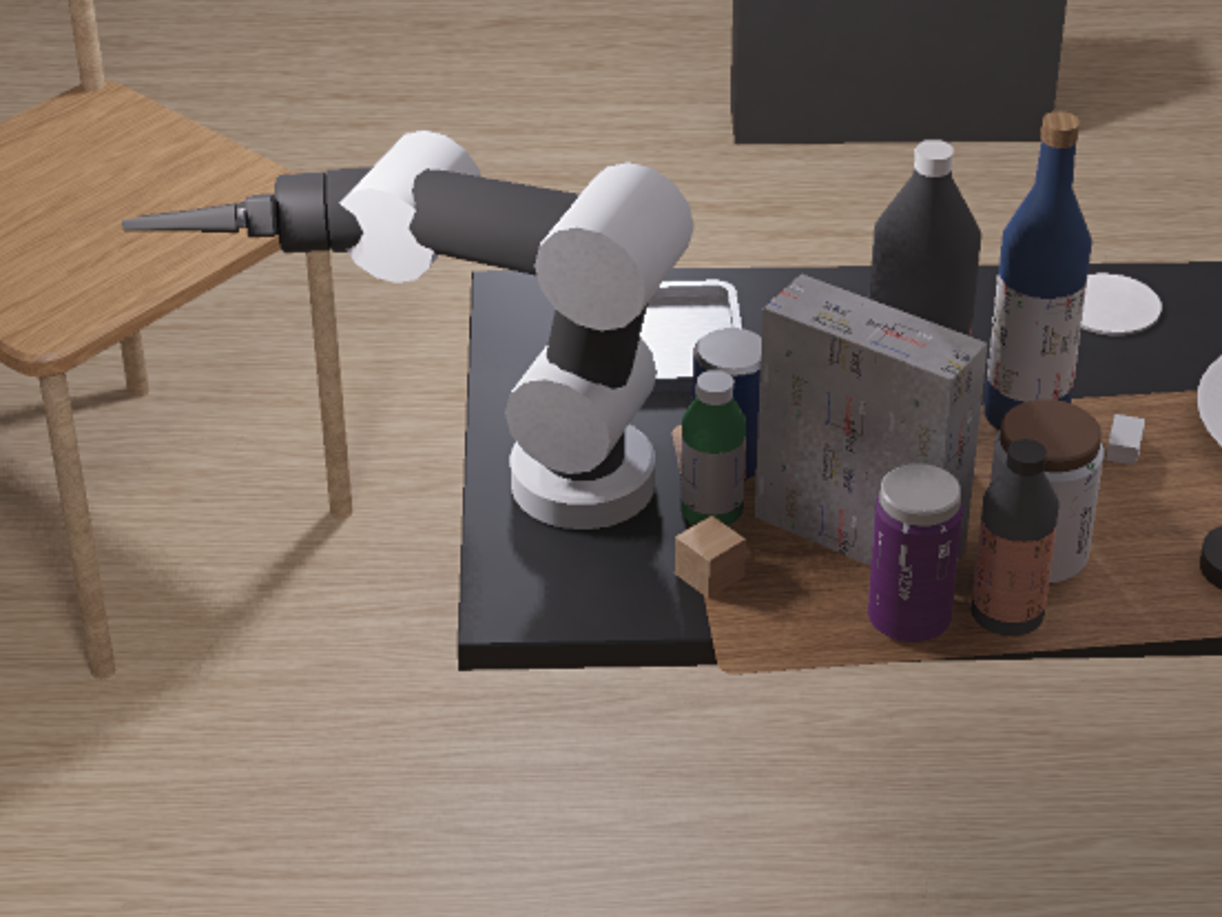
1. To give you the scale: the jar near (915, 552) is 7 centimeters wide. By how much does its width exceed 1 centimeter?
6 centimeters
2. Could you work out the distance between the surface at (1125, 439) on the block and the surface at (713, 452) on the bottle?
around 41 centimeters
